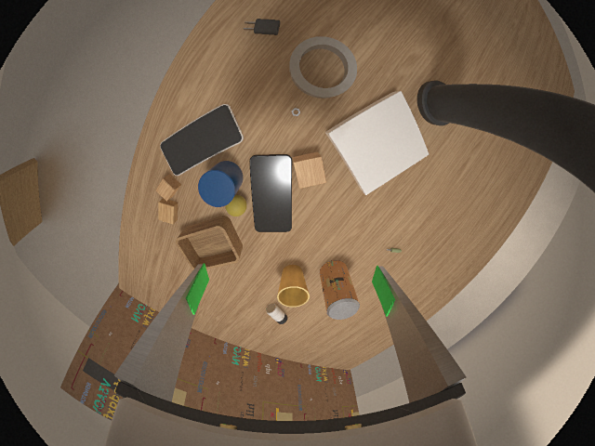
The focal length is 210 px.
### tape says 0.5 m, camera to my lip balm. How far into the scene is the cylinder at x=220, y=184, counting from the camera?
Relative to the camera, the cylinder at x=220, y=184 sits at a depth of 0.296 m.

